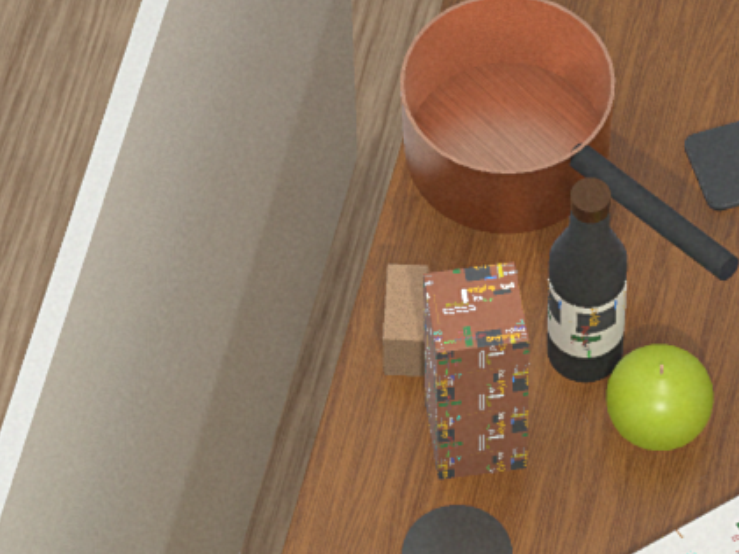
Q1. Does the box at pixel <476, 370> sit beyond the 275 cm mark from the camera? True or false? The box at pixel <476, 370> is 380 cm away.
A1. True

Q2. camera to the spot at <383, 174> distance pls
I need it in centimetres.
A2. 516 cm

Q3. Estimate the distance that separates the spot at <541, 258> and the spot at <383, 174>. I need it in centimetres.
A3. 112 cm

